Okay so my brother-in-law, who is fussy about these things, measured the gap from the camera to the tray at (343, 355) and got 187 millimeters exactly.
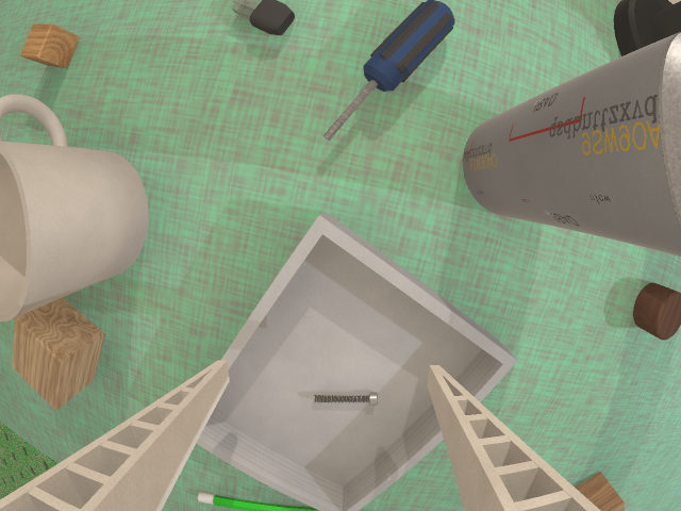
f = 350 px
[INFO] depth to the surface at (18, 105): 115 millimeters
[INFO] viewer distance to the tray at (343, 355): 187 millimeters
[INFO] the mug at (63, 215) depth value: 110 millimeters
